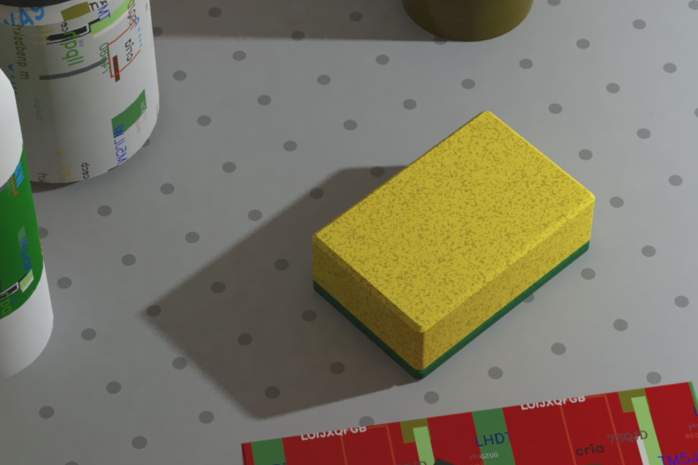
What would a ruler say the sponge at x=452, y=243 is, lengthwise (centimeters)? 10.7 centimetres
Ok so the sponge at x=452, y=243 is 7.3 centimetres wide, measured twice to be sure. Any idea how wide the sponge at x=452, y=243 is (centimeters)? 7.3 centimetres
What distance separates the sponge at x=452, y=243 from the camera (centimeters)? 99.1 centimetres
